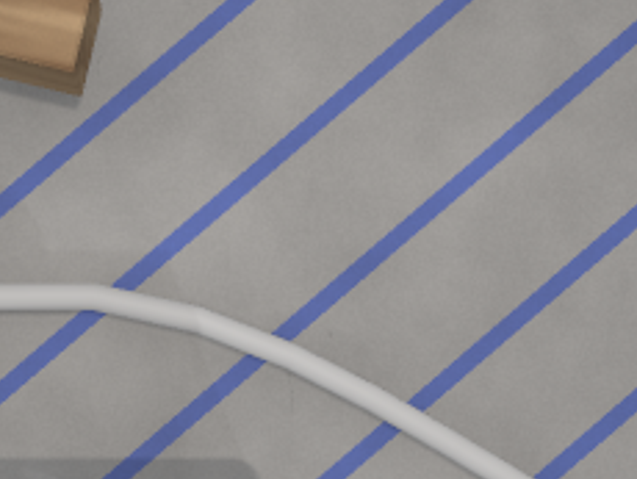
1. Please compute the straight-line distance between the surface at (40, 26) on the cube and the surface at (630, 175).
5.5 inches
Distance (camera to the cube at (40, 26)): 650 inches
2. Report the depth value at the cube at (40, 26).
Roughly 7.1 inches. The 650 inches figure must have the wrong number or unit.
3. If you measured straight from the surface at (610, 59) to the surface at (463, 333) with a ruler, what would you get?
2.9 inches
